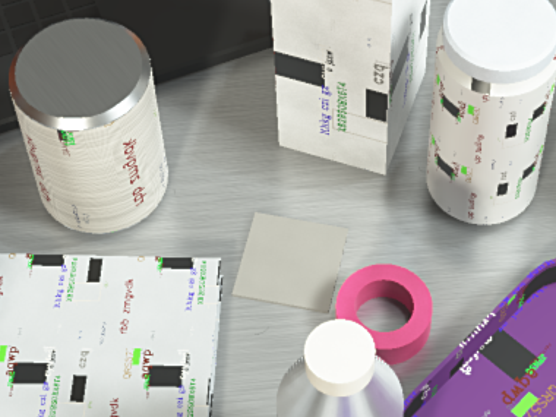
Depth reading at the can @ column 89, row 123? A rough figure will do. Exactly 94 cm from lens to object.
94 cm
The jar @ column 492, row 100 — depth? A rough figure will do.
91 cm
